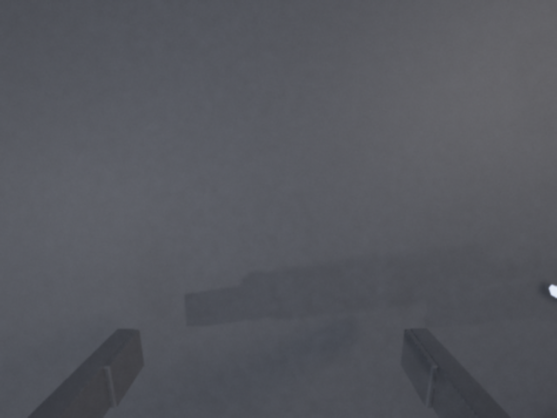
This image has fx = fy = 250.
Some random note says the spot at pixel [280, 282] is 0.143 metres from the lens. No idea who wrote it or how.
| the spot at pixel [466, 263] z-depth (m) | 0.113 |
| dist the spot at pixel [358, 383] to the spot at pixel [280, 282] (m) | 0.069 |
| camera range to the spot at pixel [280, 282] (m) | 0.116 |
